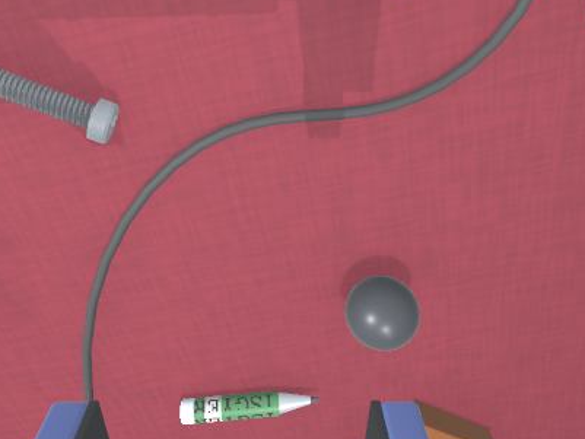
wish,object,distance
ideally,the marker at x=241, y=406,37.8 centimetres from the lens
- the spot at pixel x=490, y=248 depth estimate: 25.9 centimetres.
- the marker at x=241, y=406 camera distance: 29.4 centimetres.
